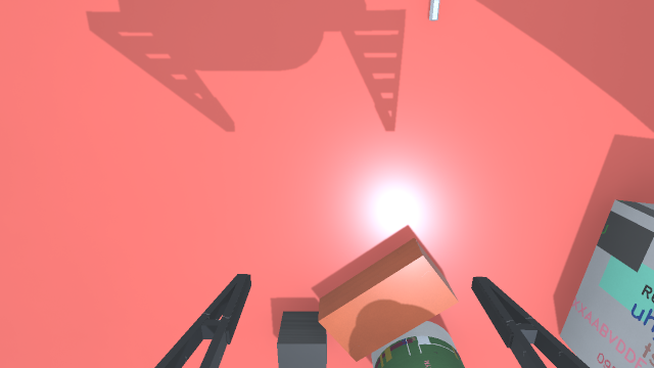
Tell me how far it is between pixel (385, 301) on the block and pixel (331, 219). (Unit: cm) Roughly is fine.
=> ~6 cm
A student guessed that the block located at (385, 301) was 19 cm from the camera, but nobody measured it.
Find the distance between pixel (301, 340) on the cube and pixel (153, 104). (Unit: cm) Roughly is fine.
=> ~16 cm
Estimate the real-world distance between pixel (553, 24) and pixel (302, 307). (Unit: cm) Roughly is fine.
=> ~21 cm
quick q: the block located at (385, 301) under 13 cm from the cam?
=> No
